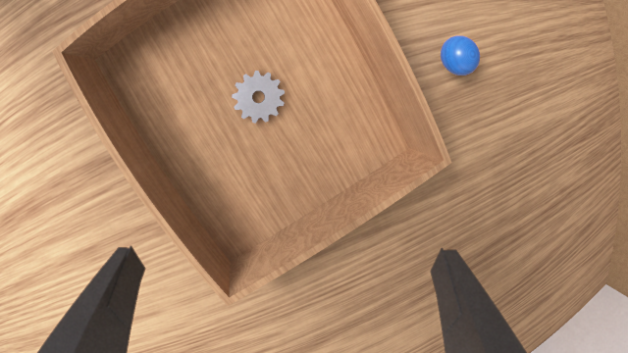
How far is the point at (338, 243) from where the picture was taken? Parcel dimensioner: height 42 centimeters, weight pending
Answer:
About 32 centimeters
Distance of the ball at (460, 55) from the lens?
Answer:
About 26 centimeters
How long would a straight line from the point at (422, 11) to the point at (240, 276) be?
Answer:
About 30 centimeters
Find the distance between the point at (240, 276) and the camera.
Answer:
About 26 centimeters
